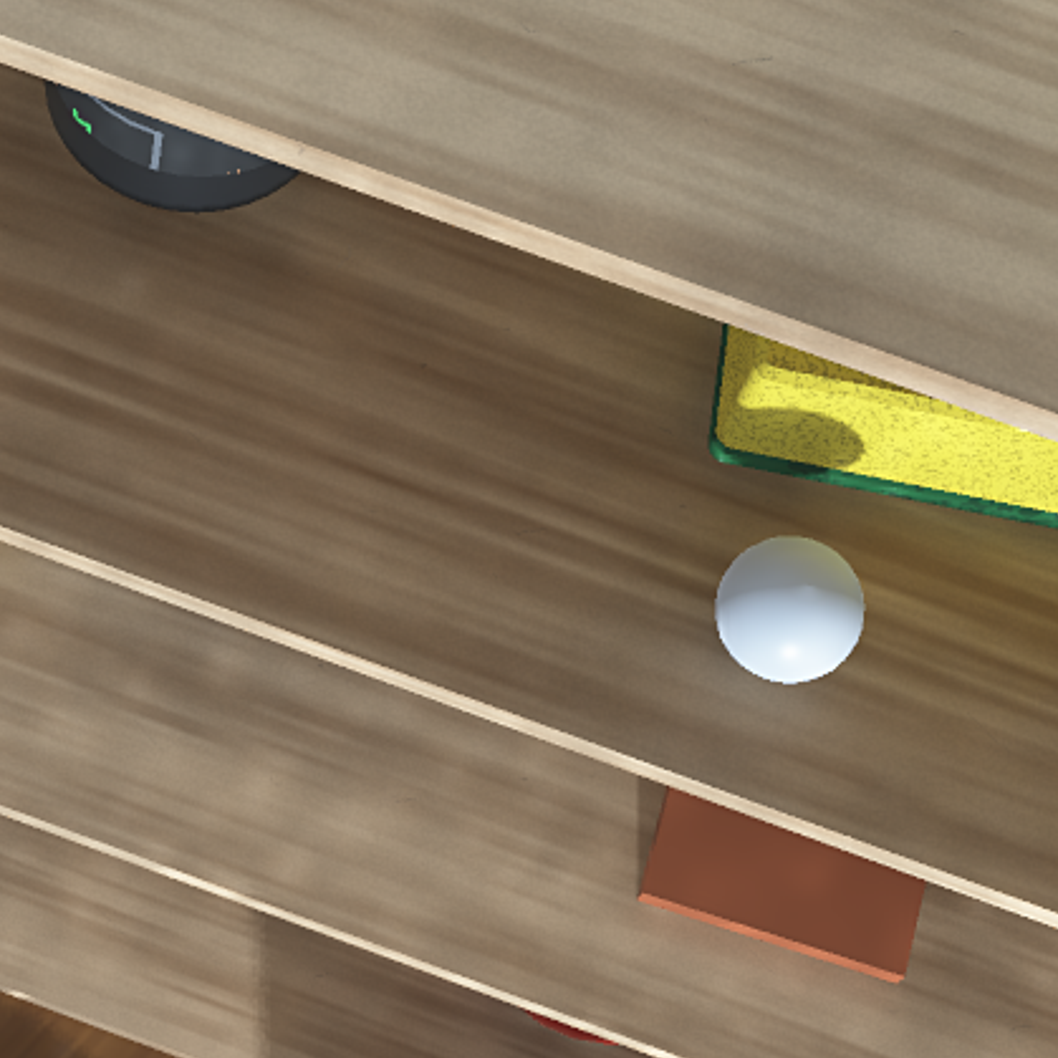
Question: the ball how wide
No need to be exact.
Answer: My estimate is 3 cm.

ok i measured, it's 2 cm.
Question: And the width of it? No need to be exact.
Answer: According to the information above, 2 cm.

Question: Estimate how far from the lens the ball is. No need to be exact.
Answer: The camera is 42 cm from the ball.

